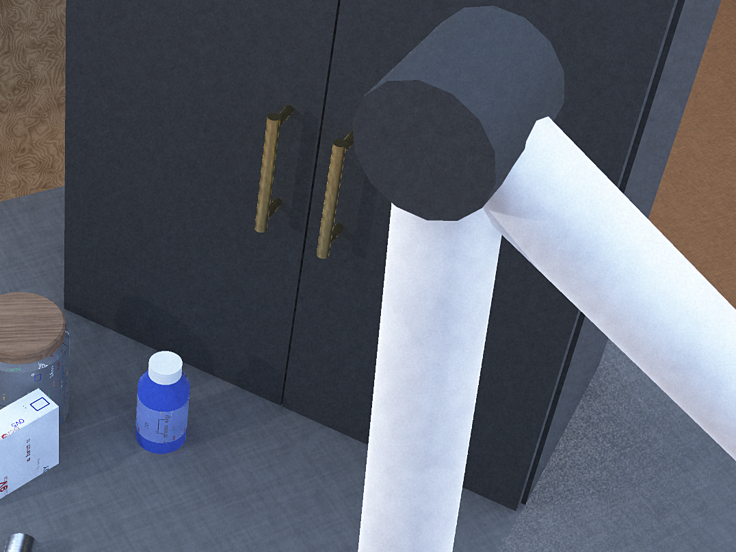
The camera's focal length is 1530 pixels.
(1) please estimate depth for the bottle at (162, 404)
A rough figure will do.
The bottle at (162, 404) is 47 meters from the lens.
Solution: I think there's been a mix-up: it looks like 1.4 meters, not 47 meters.
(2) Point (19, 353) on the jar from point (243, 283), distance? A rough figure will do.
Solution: 0.2 meters
